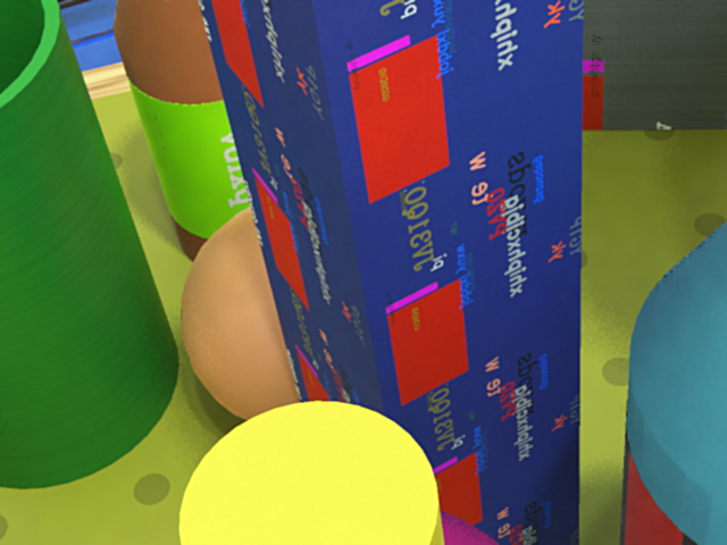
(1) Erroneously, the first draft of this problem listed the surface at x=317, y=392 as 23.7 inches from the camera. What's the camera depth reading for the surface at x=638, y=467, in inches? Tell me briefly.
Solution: Looks like 8.5 inches.
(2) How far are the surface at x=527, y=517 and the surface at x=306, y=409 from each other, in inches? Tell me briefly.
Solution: Looks like 5.2 inches.
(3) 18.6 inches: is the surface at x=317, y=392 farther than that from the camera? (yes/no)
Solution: no
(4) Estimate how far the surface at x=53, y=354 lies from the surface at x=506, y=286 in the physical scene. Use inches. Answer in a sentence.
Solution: That's roughly 4.9 inches.
